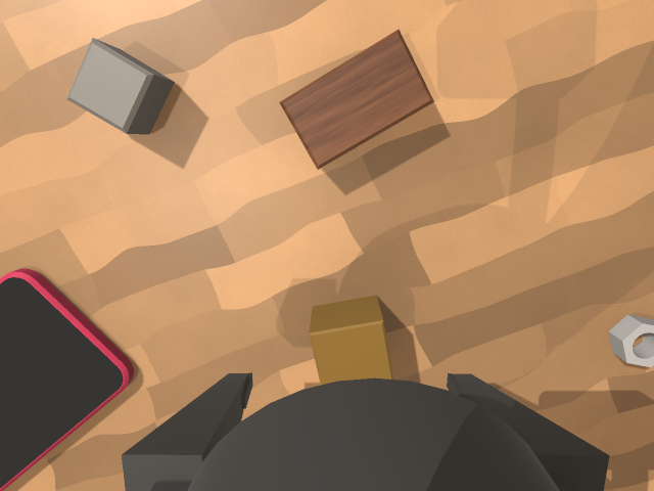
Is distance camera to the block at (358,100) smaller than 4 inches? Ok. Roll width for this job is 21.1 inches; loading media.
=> no
